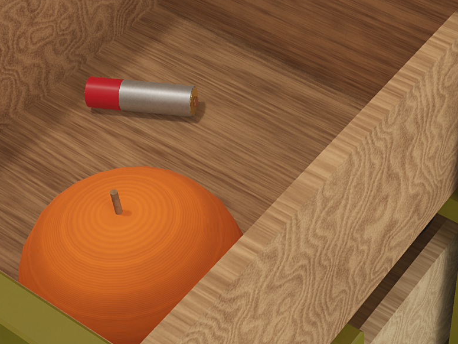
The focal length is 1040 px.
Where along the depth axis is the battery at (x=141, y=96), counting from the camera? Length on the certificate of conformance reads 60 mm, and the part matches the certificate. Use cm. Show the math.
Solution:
Actual size: about 6.0 cm (given)
Opposite edges: (84, 91), (198, 101)
Size in the image = sqrt((198 - 84)^2 + (101 - 91)^2) = 114 px
Depth = focal length * actual size / size in the image = 1040 * 6.0 / 114 = 54.7 cm
